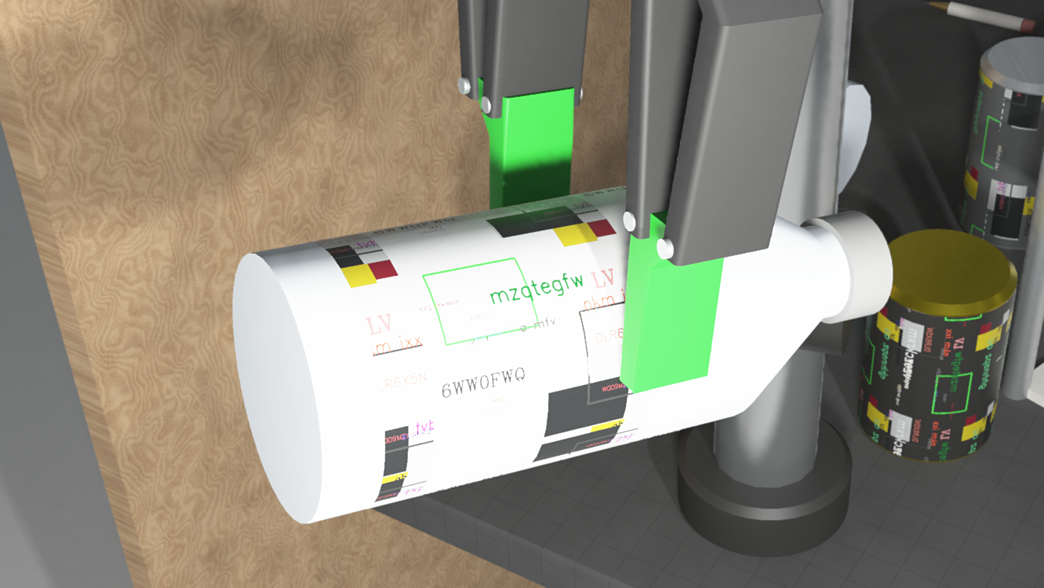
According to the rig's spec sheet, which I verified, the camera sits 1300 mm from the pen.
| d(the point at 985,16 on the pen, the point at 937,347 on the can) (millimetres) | 531 |
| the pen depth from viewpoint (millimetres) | 1300 |
